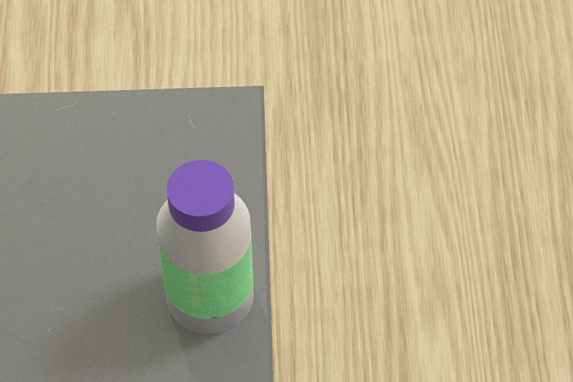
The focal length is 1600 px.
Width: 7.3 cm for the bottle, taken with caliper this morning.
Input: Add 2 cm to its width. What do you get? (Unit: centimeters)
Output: Going by the figure you gave, it's 9.3 cm.
